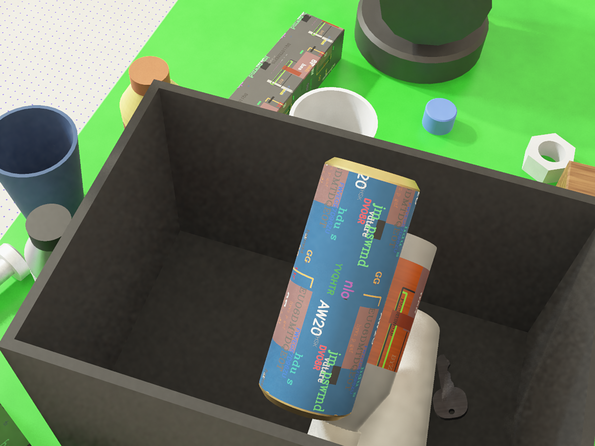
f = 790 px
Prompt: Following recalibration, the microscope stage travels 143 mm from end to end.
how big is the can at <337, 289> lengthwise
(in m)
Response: 0.133

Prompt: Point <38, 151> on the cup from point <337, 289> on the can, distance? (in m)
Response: 0.34

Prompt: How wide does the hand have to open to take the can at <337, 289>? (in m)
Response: 0.051

